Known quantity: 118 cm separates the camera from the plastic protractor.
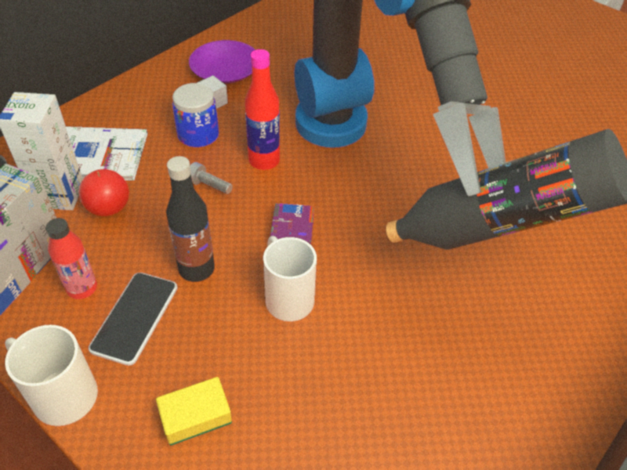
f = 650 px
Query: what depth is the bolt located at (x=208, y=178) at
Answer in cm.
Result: 116
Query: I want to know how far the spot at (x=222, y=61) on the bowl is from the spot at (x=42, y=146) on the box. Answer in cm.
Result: 53
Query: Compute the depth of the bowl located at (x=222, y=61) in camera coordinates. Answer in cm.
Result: 144
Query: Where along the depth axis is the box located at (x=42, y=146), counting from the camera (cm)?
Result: 103
